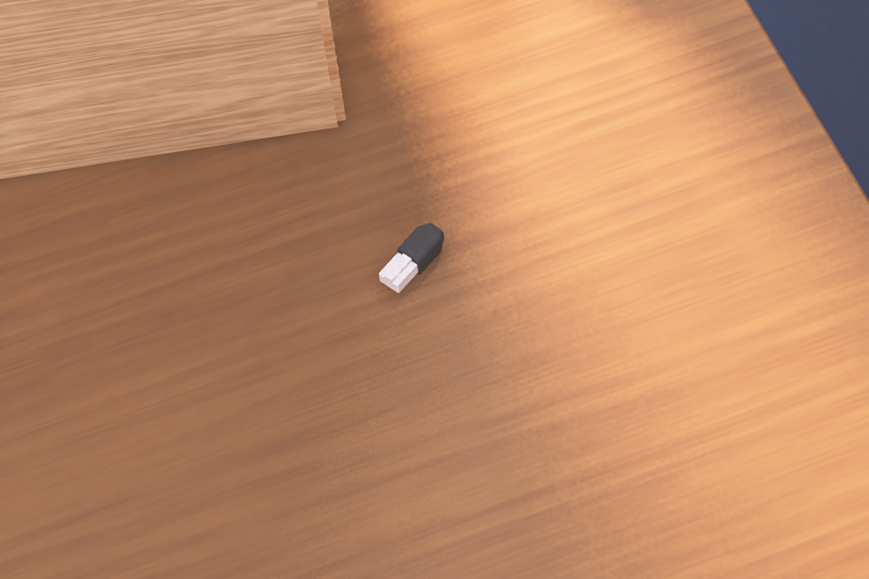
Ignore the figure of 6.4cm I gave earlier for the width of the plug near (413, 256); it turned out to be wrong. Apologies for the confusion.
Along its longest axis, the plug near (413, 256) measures 3.8cm.
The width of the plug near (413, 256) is 1.6cm.
